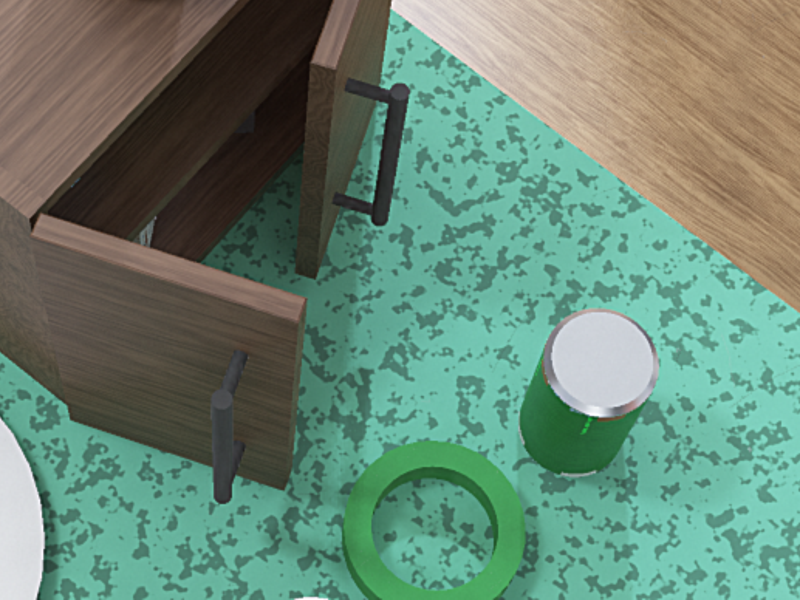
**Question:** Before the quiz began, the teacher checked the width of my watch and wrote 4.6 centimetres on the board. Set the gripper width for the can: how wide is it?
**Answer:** about 6.2 centimetres

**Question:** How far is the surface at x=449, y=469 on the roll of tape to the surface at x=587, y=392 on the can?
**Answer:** about 12.1 centimetres

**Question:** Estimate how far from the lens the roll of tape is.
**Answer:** about 123.4 centimetres

